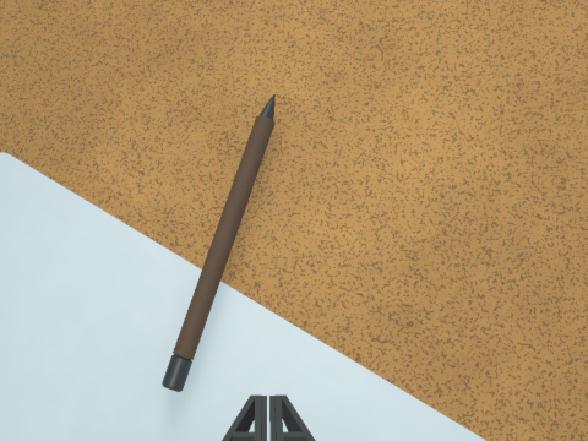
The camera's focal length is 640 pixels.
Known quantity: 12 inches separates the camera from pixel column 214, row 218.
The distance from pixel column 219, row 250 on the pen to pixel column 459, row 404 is 5 inches.
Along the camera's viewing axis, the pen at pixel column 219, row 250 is 11 inches out.
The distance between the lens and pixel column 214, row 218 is 12 inches.
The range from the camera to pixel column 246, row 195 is 12 inches.
